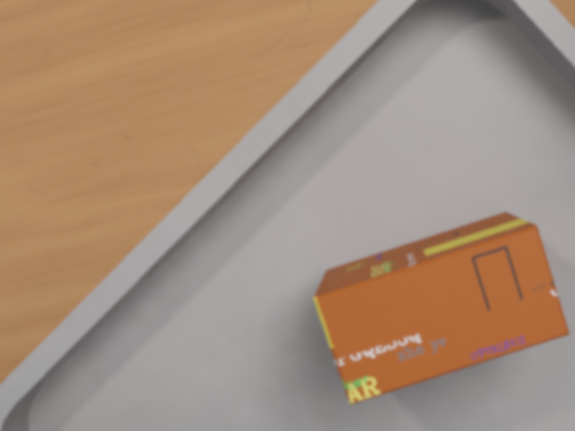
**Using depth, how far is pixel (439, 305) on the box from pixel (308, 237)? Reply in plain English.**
Approximately 72 millimeters.

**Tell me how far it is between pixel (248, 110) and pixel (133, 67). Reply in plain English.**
40 millimeters or so.

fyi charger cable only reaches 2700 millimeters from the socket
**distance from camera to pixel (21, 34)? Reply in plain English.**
The depth is 293 millimeters.

